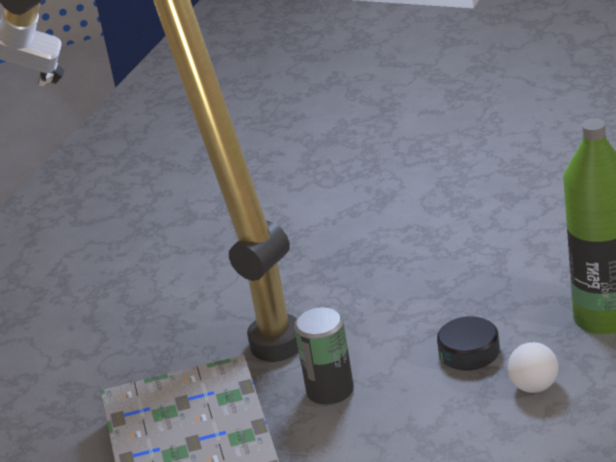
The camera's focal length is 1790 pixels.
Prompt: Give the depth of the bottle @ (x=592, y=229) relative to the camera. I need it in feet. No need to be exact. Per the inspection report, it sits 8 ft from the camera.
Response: 8

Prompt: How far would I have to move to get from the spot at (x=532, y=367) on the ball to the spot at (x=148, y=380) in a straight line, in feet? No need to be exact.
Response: 2

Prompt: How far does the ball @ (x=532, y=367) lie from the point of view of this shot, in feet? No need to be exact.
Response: 8

